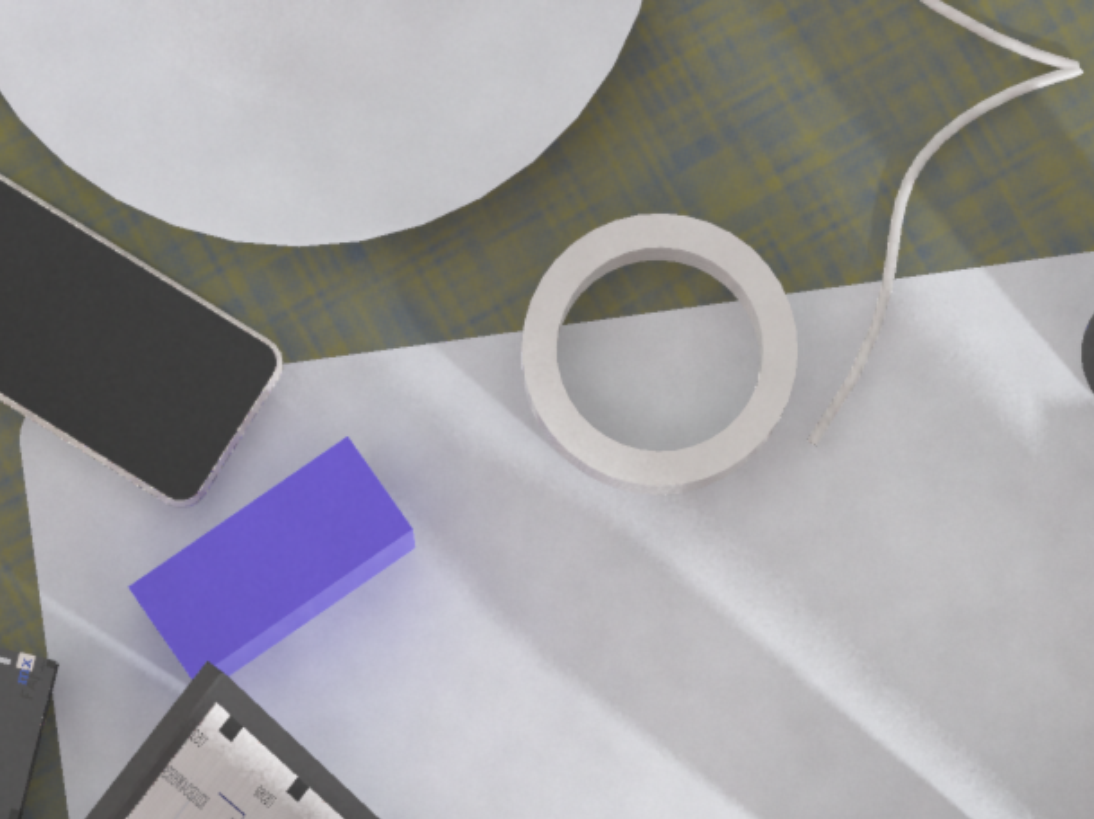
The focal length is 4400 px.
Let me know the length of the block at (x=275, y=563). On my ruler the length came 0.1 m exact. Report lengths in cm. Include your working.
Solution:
Real size ≈ 10.0 cm (as stated)
There's nothing to calculate: the length is 10.0 cm.
